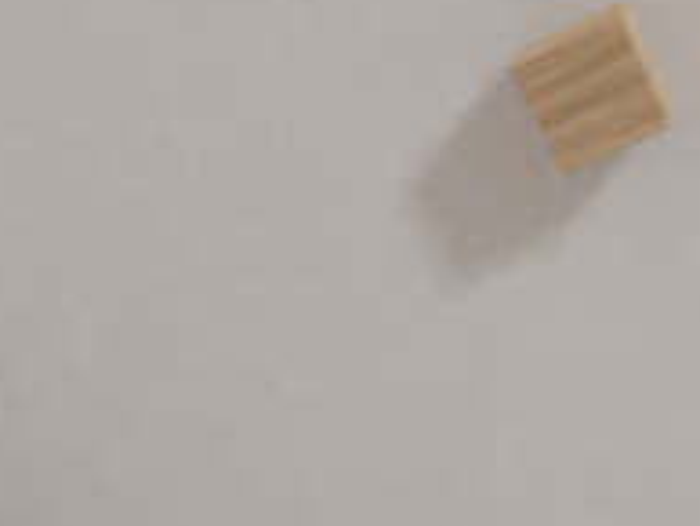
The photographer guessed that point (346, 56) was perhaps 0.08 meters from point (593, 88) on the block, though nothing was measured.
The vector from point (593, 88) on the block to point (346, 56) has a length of 0.078 meters.
